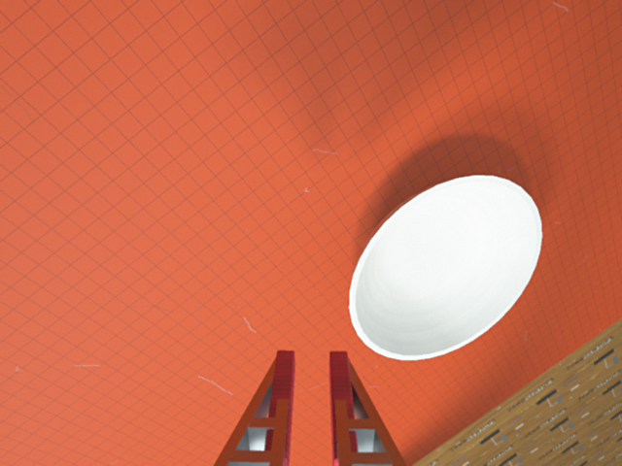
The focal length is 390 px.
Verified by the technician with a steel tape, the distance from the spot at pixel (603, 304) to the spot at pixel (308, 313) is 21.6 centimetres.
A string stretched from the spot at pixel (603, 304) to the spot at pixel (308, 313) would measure 21.6 centimetres.
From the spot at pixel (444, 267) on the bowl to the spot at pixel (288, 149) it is 10.6 centimetres.
